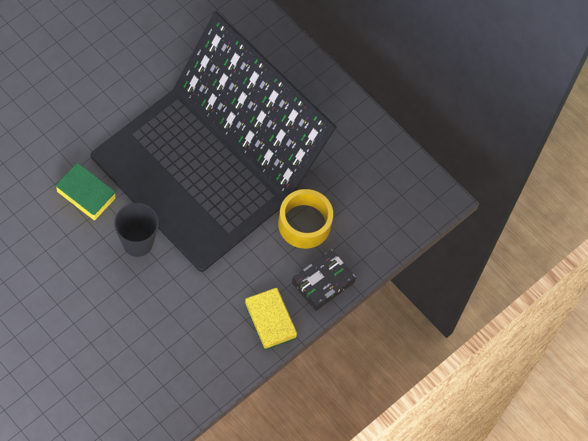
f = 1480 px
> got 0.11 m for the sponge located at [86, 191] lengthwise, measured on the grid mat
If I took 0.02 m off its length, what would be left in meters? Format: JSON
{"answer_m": 0.09}
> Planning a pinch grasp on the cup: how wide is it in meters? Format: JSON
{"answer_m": 0.08}
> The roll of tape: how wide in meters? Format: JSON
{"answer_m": 0.11}
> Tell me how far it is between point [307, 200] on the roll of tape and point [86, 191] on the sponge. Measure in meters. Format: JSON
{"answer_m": 0.45}
